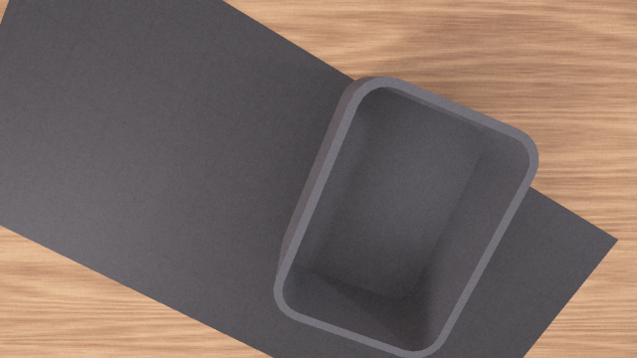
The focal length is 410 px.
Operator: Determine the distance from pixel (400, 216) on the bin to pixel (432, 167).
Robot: 1.9 inches
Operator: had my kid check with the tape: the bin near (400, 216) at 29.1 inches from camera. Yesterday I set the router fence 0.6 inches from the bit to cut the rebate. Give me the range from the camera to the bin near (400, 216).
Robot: 29.1 inches
